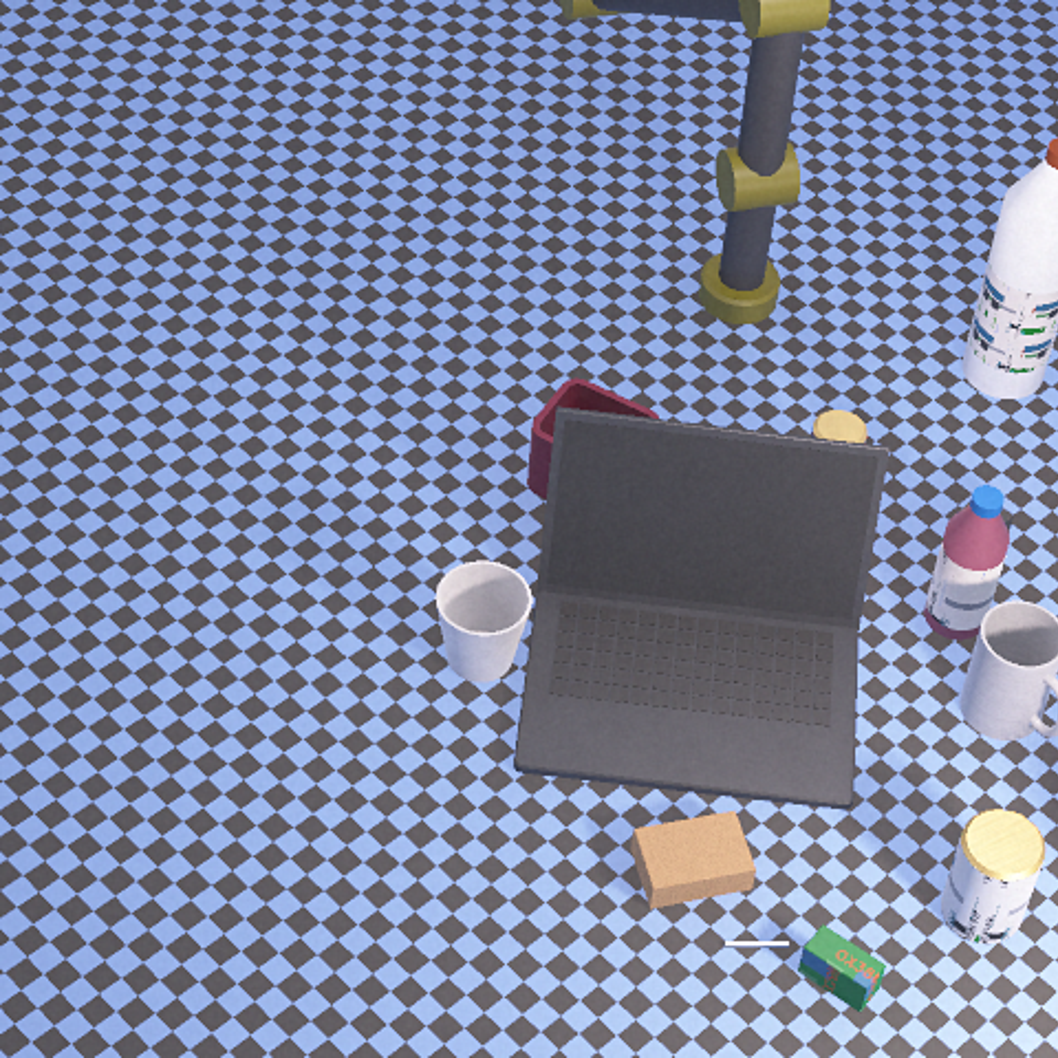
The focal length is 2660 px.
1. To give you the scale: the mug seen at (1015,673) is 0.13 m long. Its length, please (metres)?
0.13 m
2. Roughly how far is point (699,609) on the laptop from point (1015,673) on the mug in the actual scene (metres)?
0.32 m
